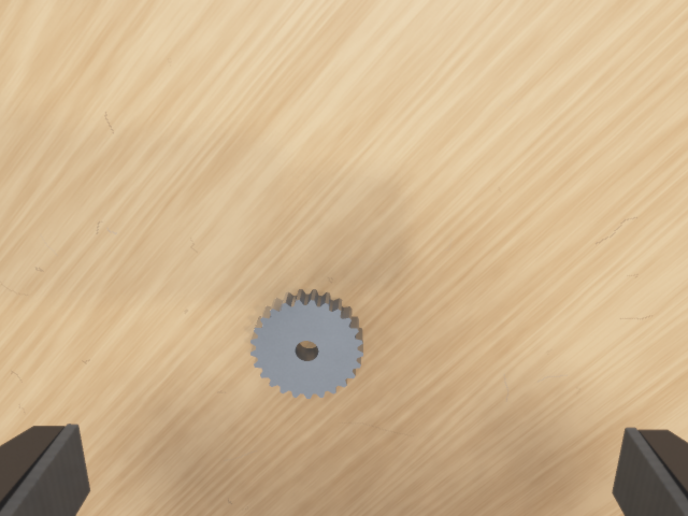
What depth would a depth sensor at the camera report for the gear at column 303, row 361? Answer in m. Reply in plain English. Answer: Close to 0.196 m.
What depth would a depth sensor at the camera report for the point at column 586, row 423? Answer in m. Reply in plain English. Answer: Around 0.211 m.
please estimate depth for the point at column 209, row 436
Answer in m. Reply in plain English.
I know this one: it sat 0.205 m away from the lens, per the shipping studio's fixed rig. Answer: It's 0.205 m away.
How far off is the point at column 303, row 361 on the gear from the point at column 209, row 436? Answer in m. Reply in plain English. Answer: I get 0.05 m.
